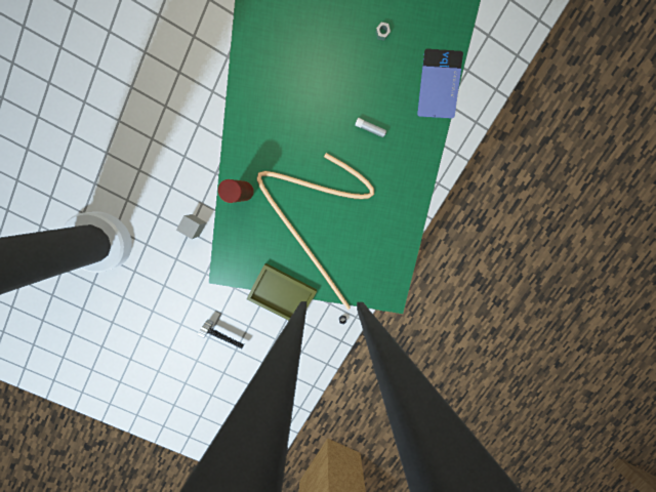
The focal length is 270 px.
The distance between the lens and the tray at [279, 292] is 43.2 centimeters.
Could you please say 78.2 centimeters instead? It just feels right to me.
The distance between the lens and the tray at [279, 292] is 43.2 centimeters.
